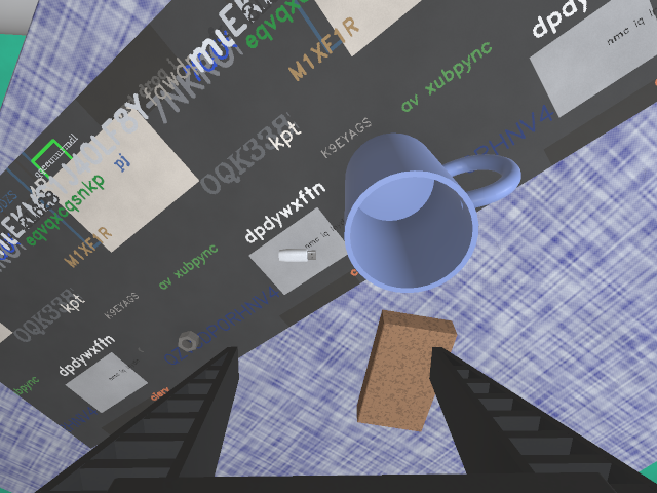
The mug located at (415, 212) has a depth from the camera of 12.3 inches.
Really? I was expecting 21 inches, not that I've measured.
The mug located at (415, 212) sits 12.3 inches from the camera.
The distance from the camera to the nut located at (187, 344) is 14.9 inches.
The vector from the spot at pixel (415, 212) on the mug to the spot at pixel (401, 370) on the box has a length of 5.6 inches.
